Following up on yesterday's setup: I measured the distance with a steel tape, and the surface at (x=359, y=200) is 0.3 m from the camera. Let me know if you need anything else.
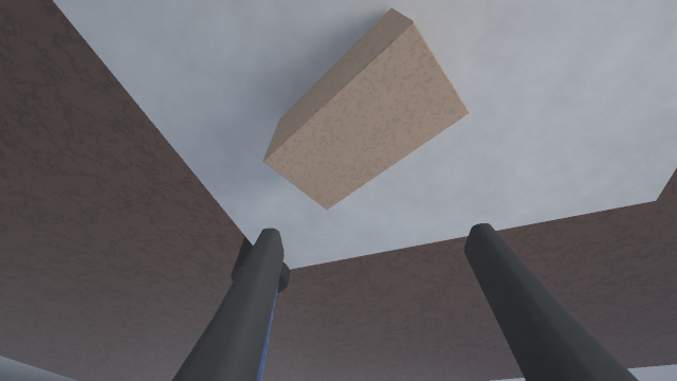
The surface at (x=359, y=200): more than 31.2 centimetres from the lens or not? nope
